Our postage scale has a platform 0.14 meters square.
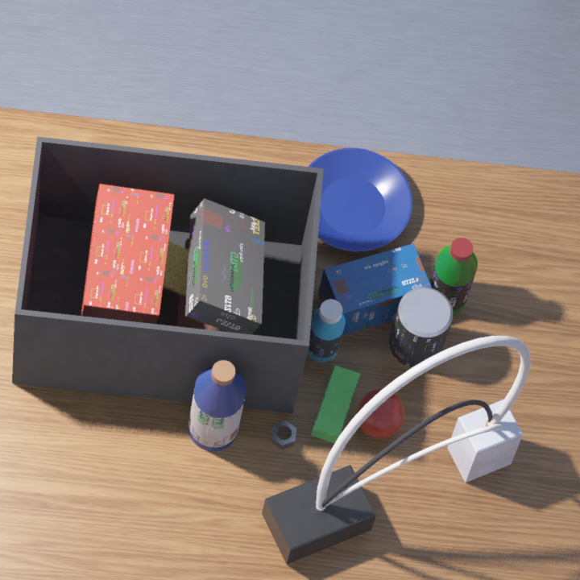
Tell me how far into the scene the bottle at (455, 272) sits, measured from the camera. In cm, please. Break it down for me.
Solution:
Real size ≈ 5.6 cm
Edges: (433, 267), (473, 281)
Apparent size = √((473 − 433)² + (281 − 267)²) = 42 px
Focal length ≈ 3190 px
Depth = focal length × real size ÷ apparent size = 3190 × 5.6 ÷ 42 = 425.3 cm
